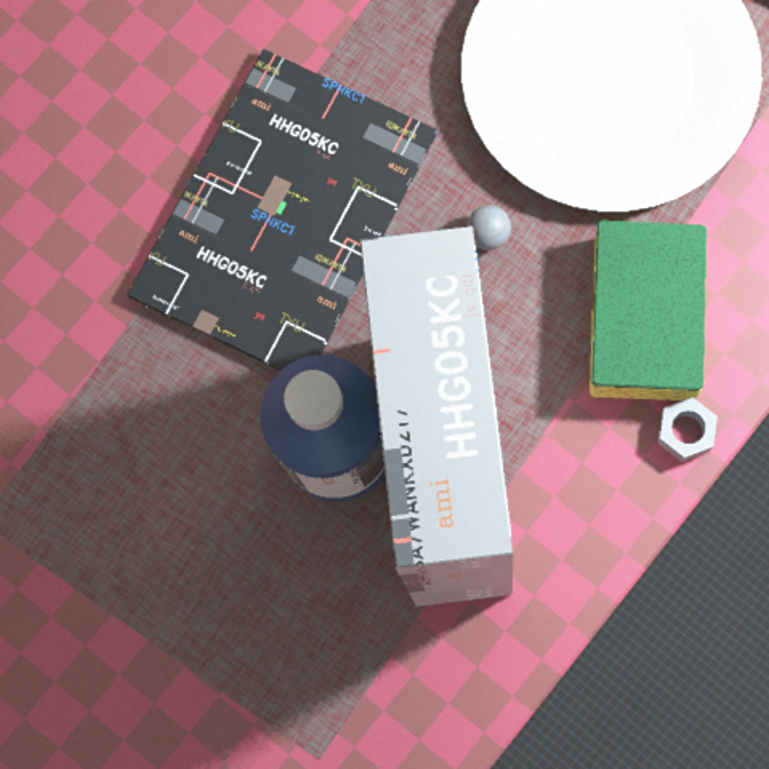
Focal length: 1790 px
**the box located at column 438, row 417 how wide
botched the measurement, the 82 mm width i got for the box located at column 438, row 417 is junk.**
57 mm

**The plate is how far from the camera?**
1132 mm

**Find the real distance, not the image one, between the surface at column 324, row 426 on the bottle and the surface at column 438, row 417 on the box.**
94 mm

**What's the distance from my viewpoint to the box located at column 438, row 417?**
884 mm

